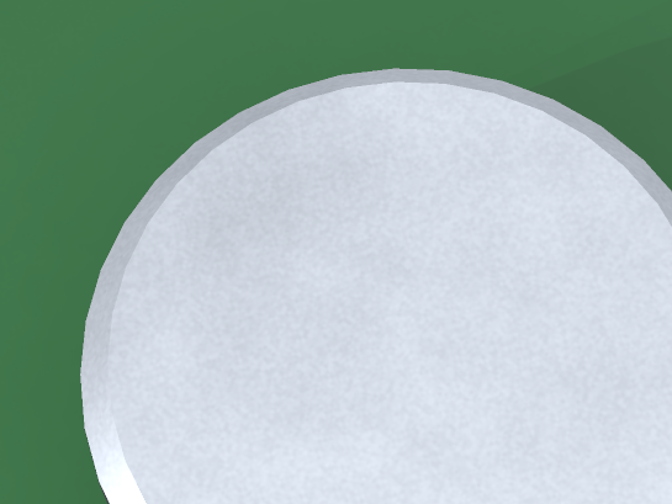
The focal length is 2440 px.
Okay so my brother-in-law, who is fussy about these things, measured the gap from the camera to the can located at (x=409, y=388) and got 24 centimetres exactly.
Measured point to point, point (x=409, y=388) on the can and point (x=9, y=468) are 5 centimetres apart.
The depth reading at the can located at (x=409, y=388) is 24 centimetres.
